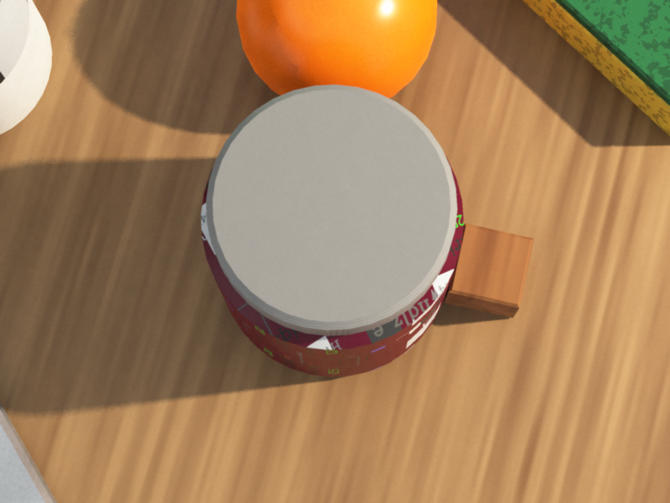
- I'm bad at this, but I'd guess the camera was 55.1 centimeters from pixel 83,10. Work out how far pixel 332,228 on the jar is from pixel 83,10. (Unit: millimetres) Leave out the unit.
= 161
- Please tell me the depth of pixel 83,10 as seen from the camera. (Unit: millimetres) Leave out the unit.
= 561
